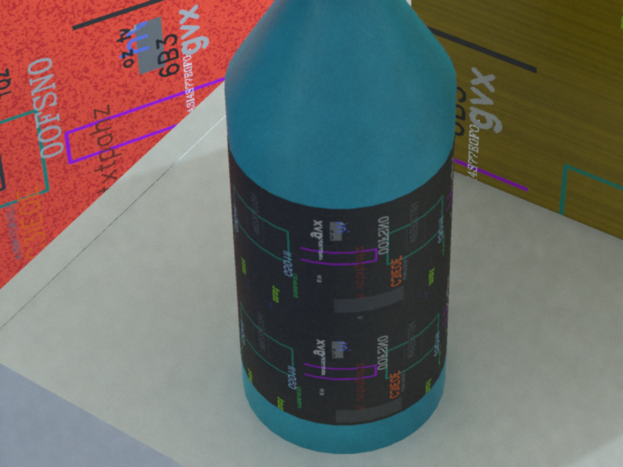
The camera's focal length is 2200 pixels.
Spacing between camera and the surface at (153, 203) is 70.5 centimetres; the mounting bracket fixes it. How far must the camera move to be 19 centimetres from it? It works out to 51.5 centimetres.
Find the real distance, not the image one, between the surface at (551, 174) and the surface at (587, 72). It comes to 4.8 centimetres.
